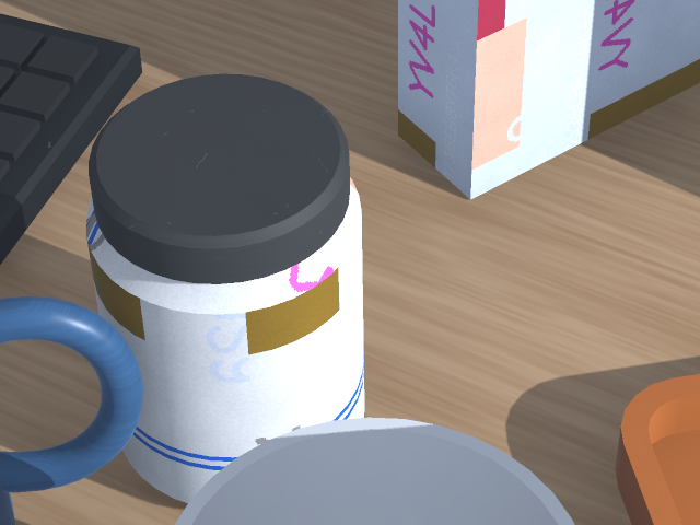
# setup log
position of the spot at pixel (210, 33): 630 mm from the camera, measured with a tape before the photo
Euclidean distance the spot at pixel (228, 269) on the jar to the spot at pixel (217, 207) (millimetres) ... 14
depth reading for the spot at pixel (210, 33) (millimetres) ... 630
